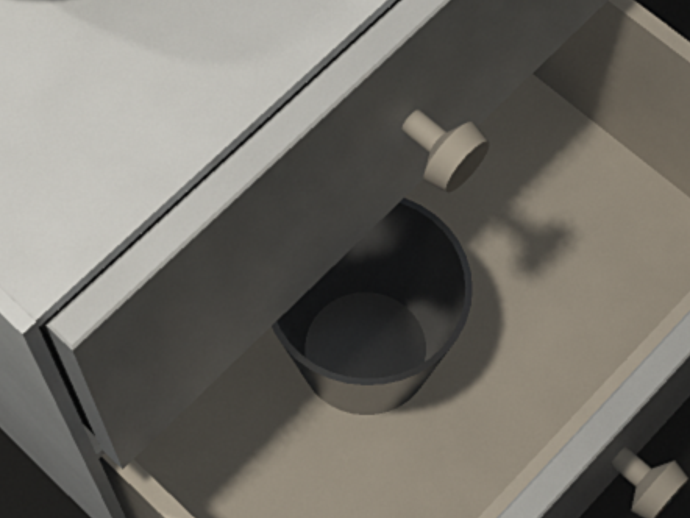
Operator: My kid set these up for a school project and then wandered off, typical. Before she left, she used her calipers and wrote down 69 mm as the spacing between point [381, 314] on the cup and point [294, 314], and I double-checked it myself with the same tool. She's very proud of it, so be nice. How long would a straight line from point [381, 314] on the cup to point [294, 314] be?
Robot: 69 mm
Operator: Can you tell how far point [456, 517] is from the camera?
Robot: Approximately 1054 mm
